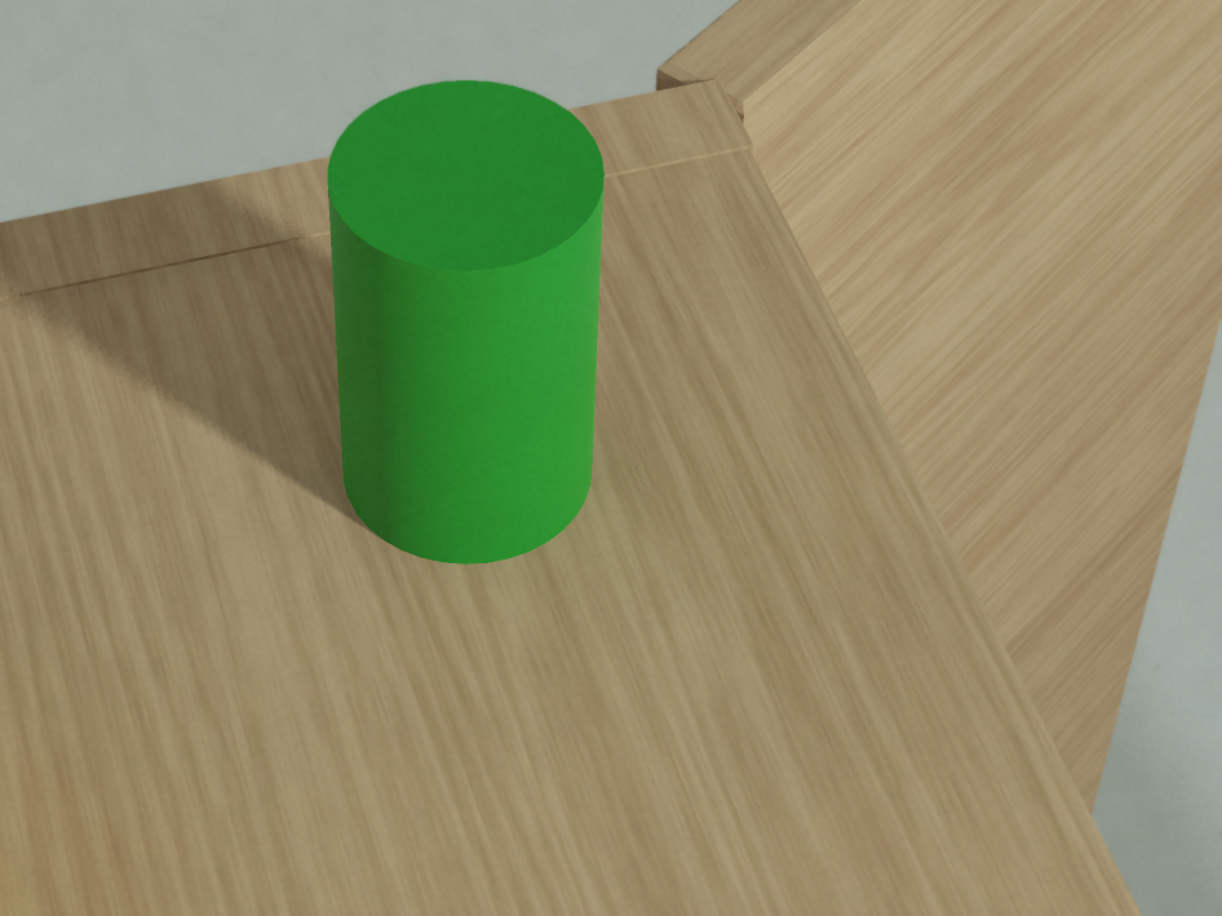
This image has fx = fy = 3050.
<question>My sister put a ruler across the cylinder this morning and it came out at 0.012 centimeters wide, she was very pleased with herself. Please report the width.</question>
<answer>I think there's been a mix-up: it looks like 2.8 centimeters, not 0.012 centimeters.</answer>
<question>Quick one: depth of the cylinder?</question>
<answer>Approx. 30.8 centimeters.</answer>
